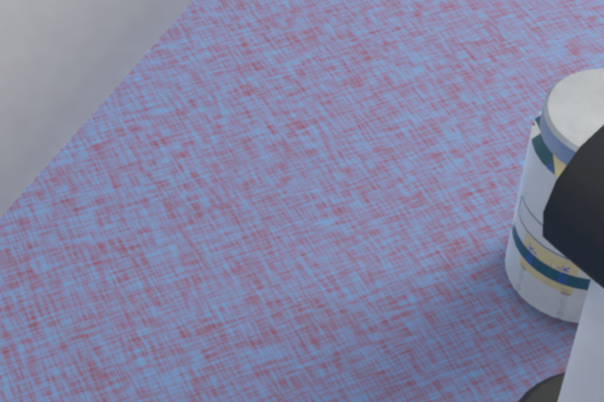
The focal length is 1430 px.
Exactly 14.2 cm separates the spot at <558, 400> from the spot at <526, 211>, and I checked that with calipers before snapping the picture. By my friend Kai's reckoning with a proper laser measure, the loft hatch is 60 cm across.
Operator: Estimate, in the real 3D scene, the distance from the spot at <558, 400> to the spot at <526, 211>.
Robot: 14.2 cm.
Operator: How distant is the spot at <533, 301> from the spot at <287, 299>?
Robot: About 15.5 cm.
